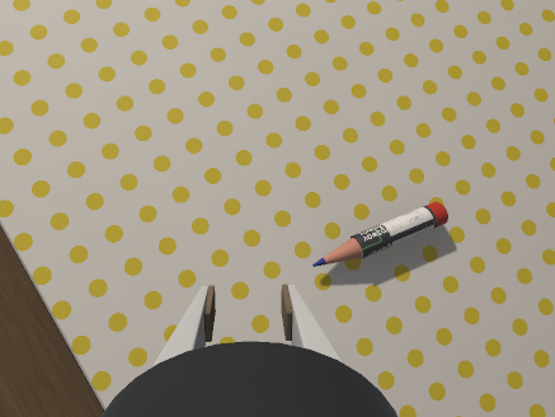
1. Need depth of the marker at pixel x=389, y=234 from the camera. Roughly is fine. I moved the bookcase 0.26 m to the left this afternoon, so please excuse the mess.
approximately 0.26 m
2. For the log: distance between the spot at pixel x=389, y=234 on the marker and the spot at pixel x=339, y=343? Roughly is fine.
approximately 0.08 m
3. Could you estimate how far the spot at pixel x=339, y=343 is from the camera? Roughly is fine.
approximately 0.26 m
